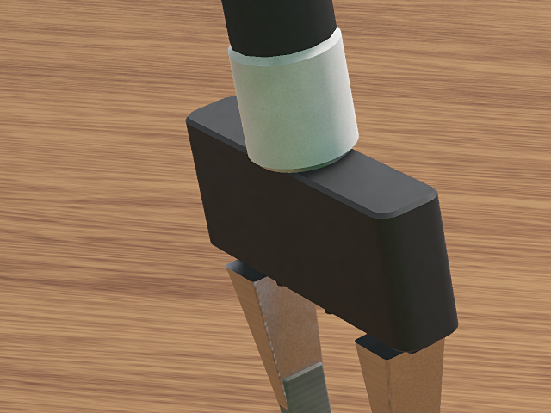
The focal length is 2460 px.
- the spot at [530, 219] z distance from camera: 2026 mm
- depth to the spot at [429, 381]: 924 mm
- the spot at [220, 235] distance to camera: 984 mm
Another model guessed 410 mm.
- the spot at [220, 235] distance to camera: 984 mm
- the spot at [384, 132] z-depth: 2188 mm
